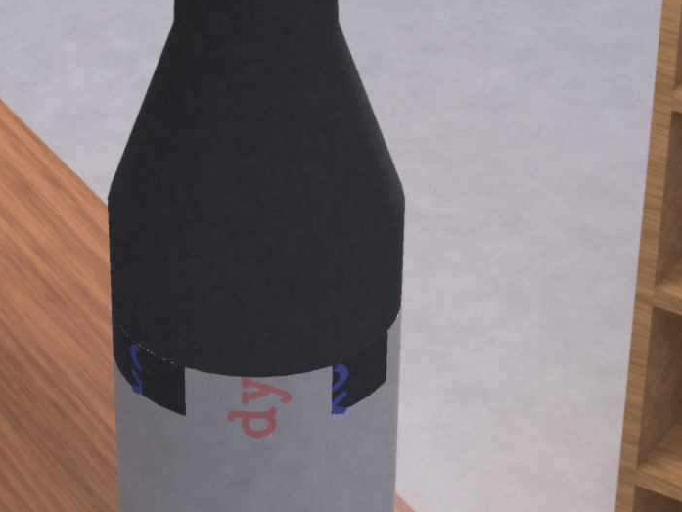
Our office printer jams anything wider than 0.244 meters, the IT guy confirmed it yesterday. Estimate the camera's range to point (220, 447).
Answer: 0.509 meters
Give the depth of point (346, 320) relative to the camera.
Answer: 0.499 meters
